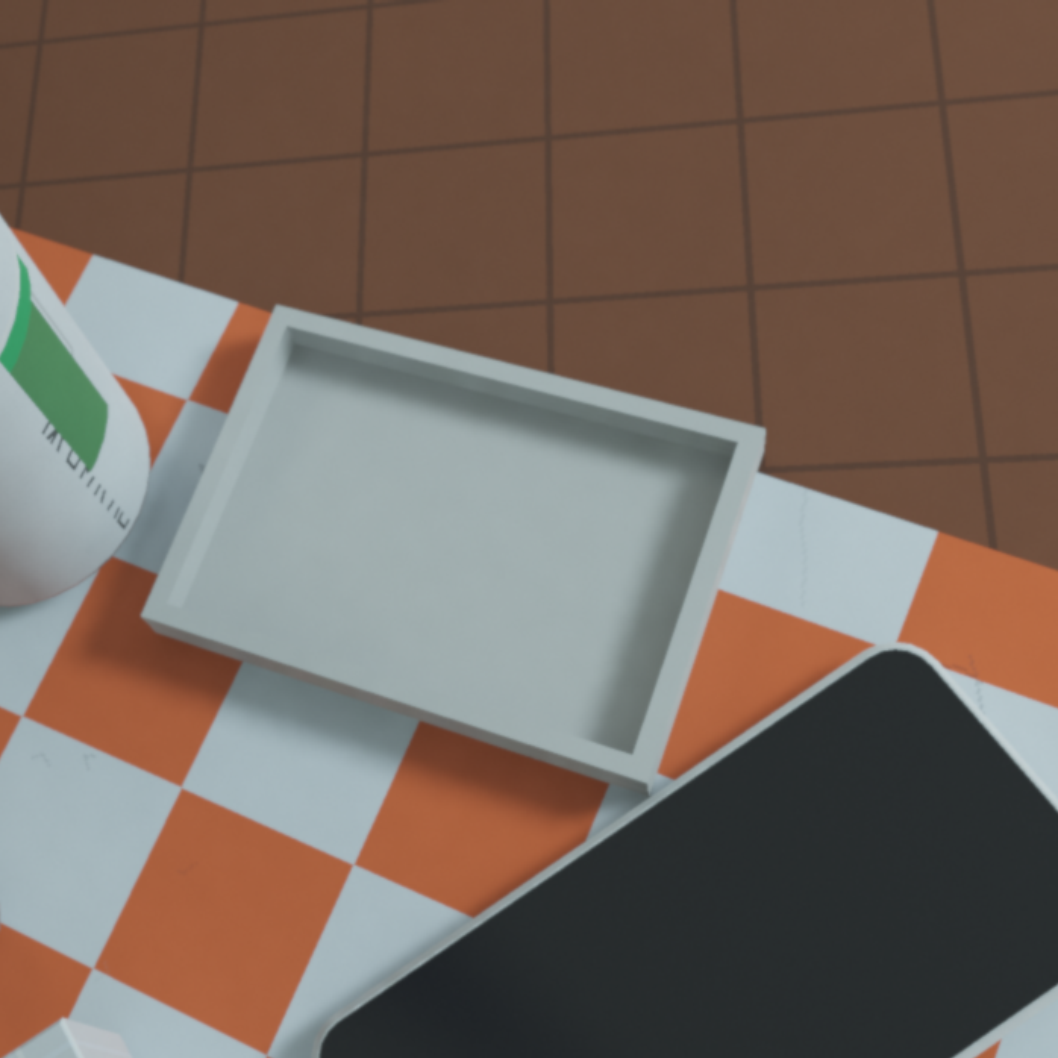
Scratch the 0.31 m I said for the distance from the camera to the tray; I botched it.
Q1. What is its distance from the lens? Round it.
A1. 0.38 m

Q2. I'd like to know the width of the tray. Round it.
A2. 0.08 m

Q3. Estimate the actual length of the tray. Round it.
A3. 0.12 m

